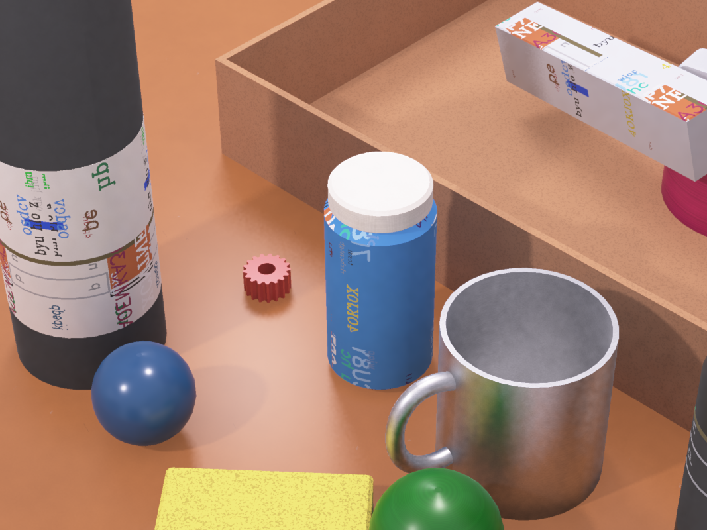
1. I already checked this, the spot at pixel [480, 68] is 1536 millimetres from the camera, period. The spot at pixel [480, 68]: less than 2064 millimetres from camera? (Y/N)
Y
